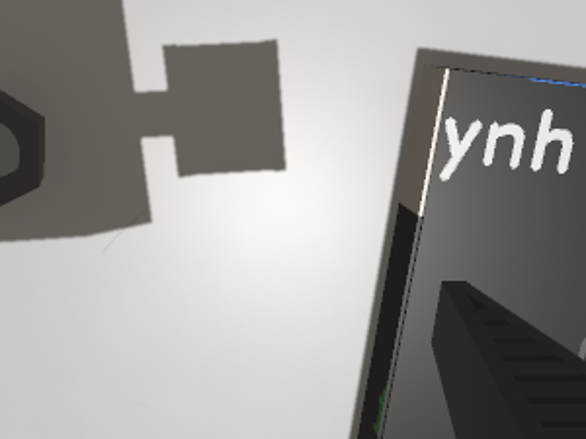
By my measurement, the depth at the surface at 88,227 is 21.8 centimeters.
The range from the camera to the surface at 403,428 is 23.6 centimeters.
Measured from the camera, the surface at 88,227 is 21.8 centimeters away.
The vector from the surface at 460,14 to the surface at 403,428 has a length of 12.1 centimeters.
